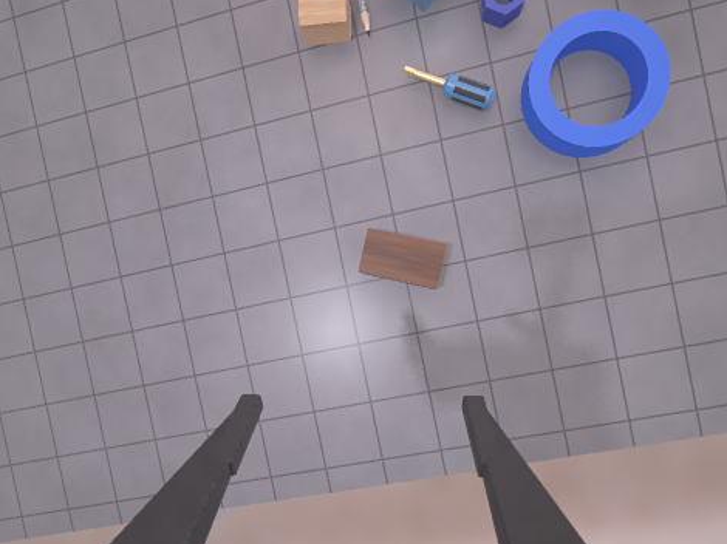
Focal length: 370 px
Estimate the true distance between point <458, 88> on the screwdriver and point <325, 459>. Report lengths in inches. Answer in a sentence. Going straight from point <458, 88> on the screwdriver to point <325, 459> covers 14.1 inches.
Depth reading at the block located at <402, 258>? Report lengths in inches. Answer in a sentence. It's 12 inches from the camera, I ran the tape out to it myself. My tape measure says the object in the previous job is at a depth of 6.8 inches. The camera sees the block located at <402, 258> at a depth of 12 inches.
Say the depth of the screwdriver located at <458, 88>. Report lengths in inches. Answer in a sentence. The camera sees the screwdriver located at <458, 88> at a depth of 12.4 inches.
